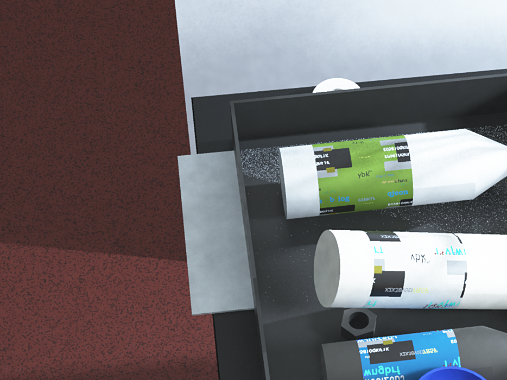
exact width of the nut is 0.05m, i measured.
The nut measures 0.05m across.
